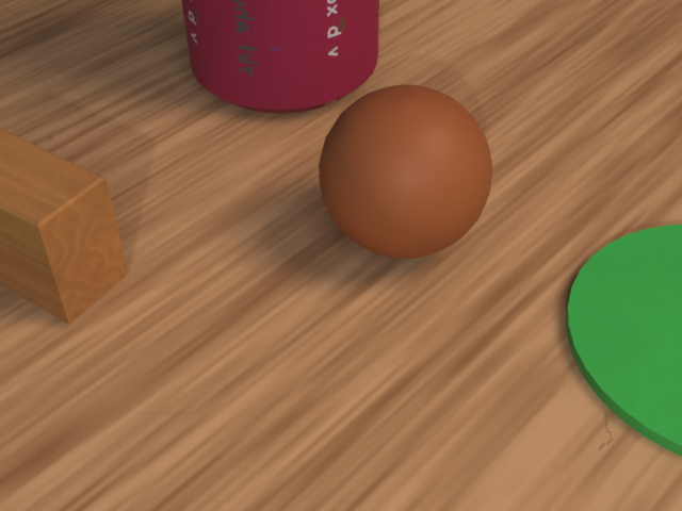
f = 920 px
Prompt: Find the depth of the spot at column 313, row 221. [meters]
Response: 0.316 meters, roughly.

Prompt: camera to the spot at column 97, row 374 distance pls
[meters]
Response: Maybe 0.268 meters.

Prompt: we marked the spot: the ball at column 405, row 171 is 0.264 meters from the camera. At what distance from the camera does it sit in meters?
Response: The camera is 0.264 meters from the ball at column 405, row 171.

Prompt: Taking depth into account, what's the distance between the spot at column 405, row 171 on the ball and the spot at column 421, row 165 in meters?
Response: 0.005 meters

